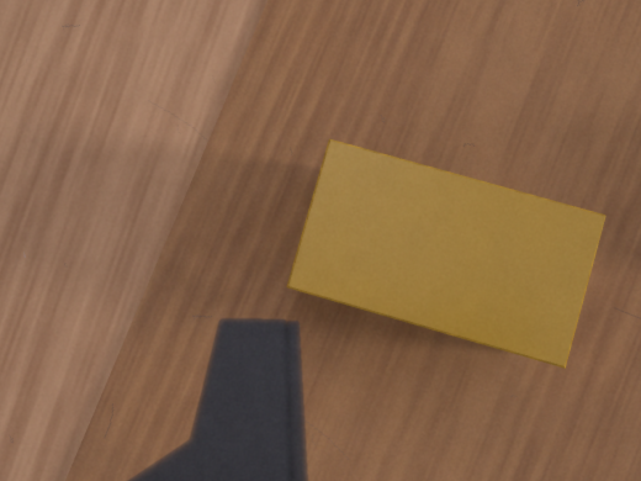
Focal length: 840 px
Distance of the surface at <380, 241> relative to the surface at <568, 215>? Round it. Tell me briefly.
About 2 inches.
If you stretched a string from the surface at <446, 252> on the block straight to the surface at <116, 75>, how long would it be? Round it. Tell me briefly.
roughly 5 inches
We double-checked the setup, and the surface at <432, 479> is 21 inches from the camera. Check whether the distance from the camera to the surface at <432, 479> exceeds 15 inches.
yes
